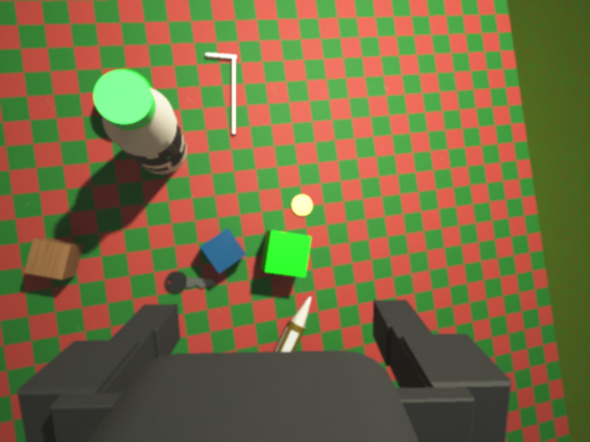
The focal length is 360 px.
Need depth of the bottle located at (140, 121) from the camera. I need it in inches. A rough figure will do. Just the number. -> 8
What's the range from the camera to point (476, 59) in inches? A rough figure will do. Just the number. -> 15
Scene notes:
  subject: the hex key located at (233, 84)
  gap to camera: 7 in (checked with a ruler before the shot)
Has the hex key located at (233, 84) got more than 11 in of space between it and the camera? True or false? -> False.
